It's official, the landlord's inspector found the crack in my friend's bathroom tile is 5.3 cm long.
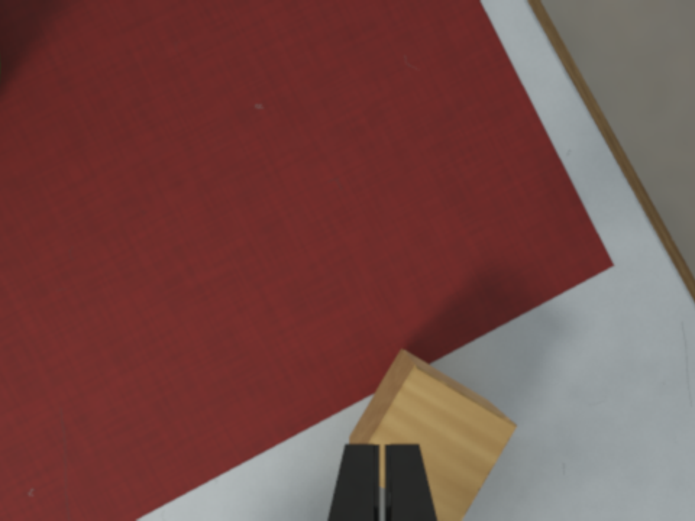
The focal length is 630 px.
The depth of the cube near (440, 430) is 17.7 cm.
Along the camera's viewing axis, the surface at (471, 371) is 21.3 cm out.
